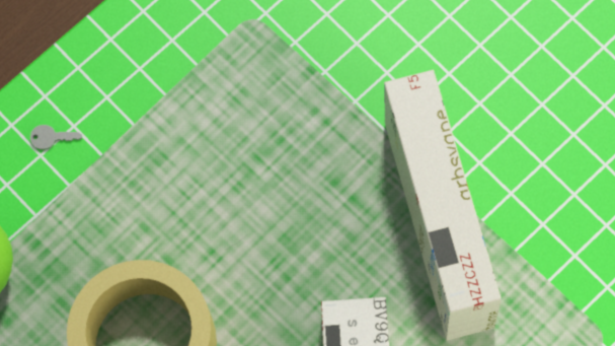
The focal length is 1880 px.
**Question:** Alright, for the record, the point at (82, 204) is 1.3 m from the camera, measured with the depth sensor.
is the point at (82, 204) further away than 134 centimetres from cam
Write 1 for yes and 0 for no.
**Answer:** 0

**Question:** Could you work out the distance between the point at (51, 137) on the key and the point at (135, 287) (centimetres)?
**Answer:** 13

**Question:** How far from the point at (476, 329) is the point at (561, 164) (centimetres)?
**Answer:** 13

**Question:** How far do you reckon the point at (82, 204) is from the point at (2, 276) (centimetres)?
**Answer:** 8

